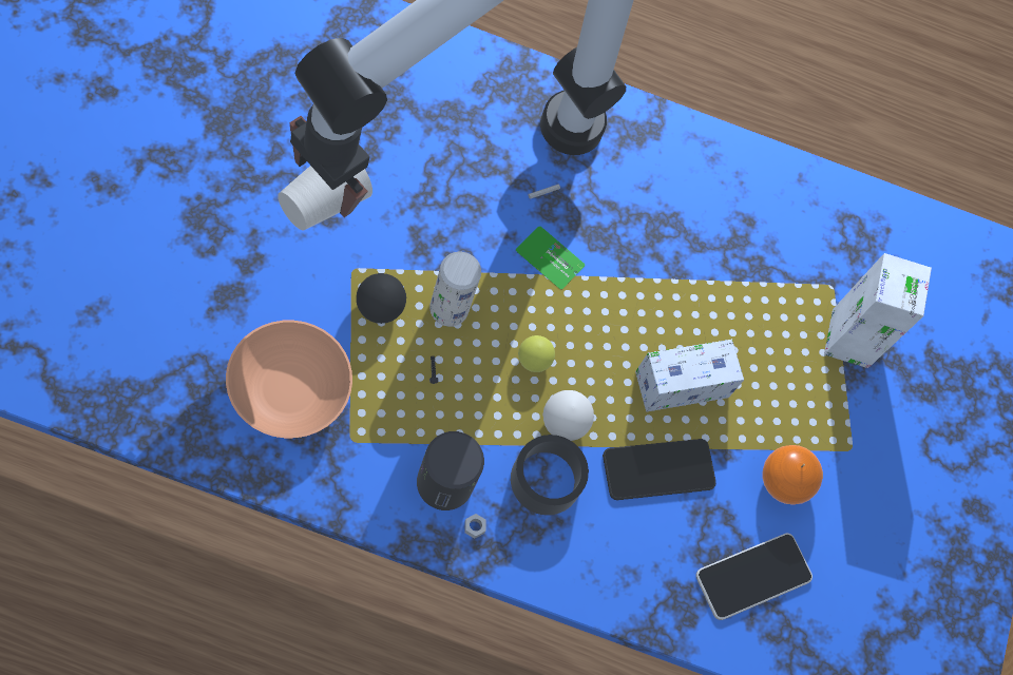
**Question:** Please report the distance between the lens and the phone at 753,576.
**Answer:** About 1.98 m

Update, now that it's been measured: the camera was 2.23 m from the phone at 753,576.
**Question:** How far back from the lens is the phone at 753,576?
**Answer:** 2.23 m

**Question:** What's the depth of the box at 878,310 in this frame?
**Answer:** About 2.21 m

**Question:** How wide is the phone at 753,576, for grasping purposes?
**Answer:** About 0.08 m

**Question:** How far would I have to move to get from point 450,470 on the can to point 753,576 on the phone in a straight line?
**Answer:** About 0.49 m

